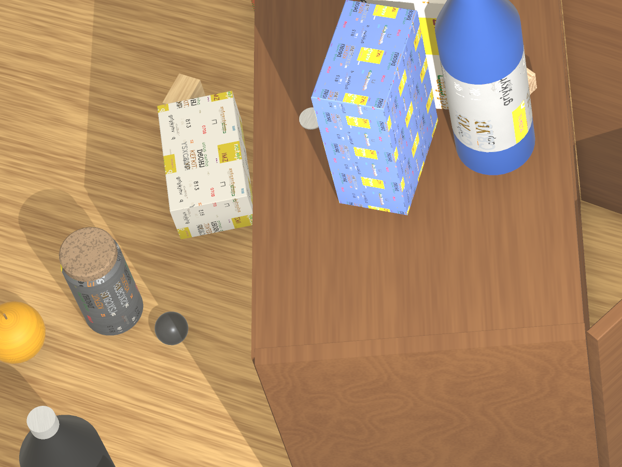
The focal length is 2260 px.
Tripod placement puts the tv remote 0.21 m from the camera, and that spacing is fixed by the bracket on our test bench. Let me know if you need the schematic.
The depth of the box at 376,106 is 1.98 m.
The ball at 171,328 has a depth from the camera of 2.64 m.
